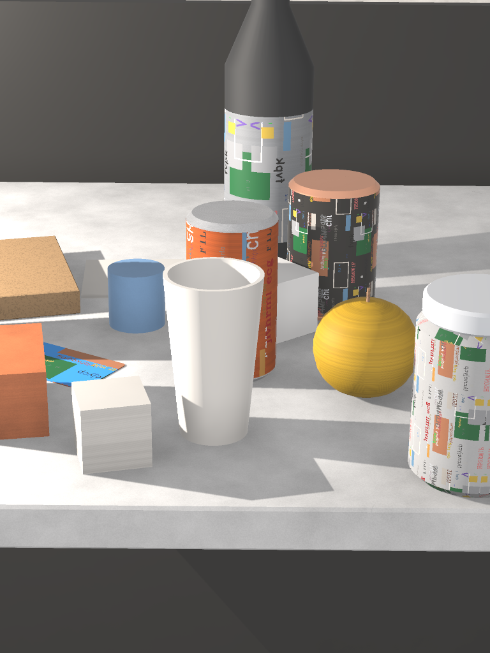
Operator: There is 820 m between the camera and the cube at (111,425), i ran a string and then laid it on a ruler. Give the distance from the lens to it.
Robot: About 820 millimetres, going by the photo. Is 820 m a typo?
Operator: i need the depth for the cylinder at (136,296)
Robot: About 1033 millimetres.
